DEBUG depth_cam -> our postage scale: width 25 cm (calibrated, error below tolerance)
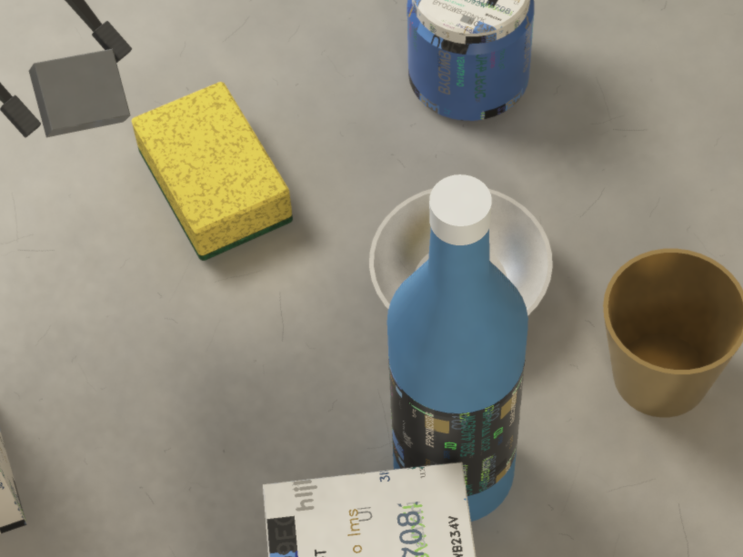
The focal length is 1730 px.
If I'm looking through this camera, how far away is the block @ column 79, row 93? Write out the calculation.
Real span ~ 4.5 cm
Endpoints: (36, 101), (121, 84)
Span in pixels = sqrt((121 - 36)**2 + (101 - 84)**2) = 87 px
Distance = focal length * real span / span in pixels = 1730 * 4.5 / 87 = 89.5 cm
